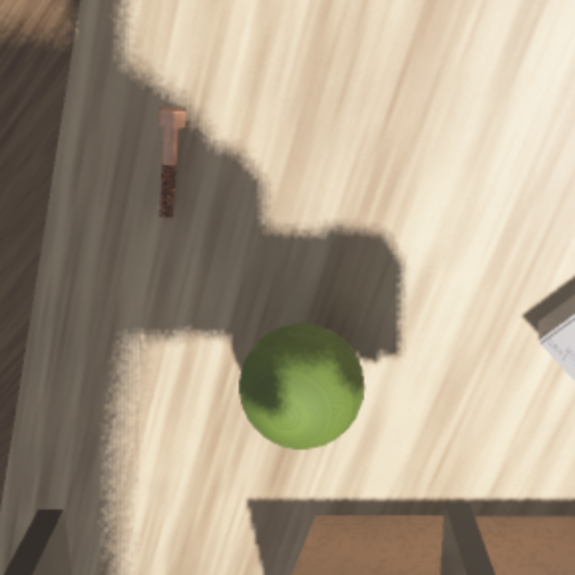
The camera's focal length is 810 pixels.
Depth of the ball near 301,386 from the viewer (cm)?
23.7 cm

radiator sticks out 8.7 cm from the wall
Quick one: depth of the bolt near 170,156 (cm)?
25.7 cm

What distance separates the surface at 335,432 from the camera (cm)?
24.6 cm

